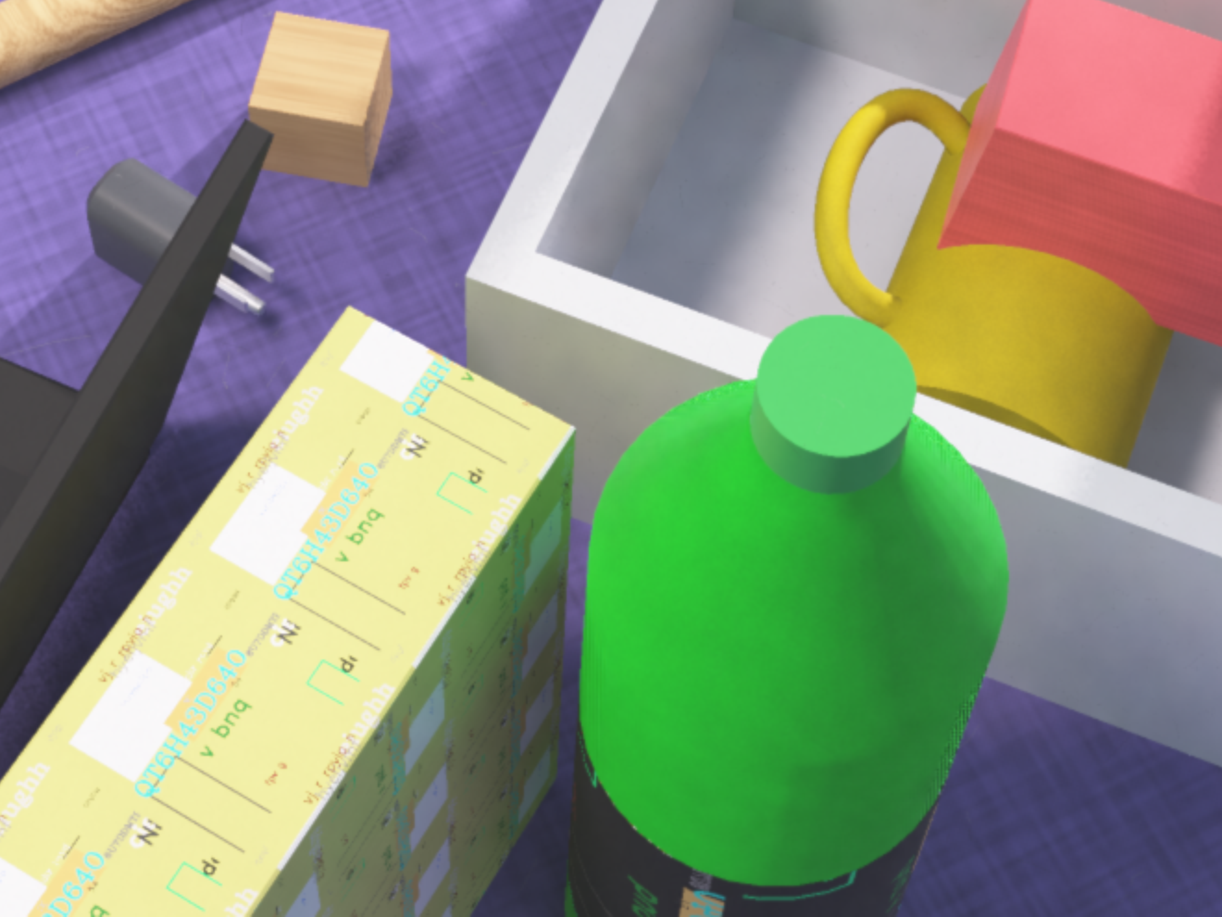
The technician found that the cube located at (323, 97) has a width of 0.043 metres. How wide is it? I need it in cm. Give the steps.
Real span ≈ 4.3 cm, as given
Answer: 4.3 cm
